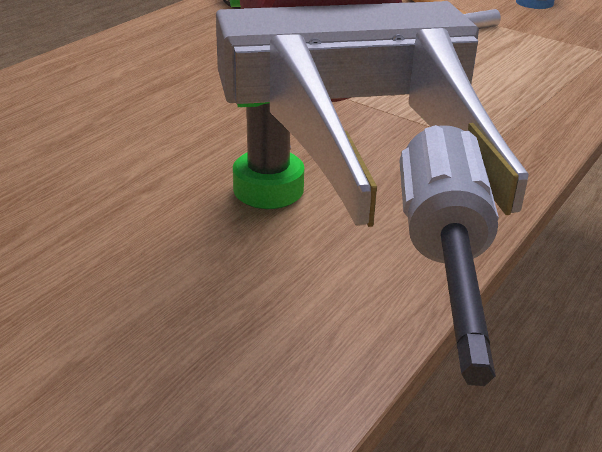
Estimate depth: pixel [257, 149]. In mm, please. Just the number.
777
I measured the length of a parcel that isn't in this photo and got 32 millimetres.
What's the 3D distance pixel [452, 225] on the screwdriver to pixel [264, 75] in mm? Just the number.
122
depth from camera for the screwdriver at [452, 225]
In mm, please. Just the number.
209
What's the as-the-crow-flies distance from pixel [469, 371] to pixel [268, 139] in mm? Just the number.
618
